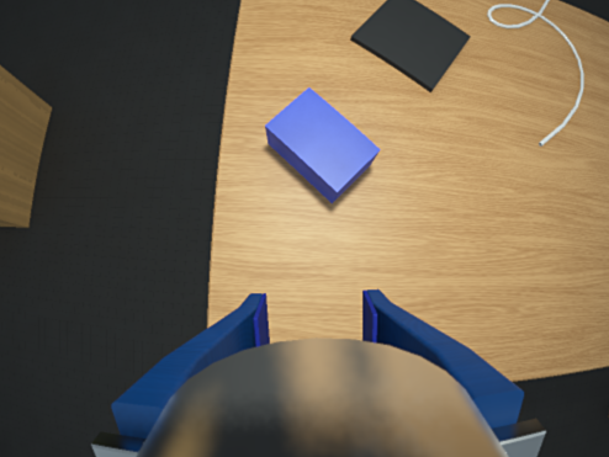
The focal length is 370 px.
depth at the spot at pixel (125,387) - 109.1 centimeters.
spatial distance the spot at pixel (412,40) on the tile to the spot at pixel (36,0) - 207.8 centimeters.
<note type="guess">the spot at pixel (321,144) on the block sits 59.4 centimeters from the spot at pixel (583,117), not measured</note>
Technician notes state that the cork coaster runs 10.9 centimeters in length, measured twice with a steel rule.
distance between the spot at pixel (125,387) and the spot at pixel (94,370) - 13.2 centimeters.
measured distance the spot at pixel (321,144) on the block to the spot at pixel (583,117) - 36.3 centimeters.
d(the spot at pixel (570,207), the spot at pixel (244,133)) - 37.1 centimeters.
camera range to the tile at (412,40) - 37 centimeters.
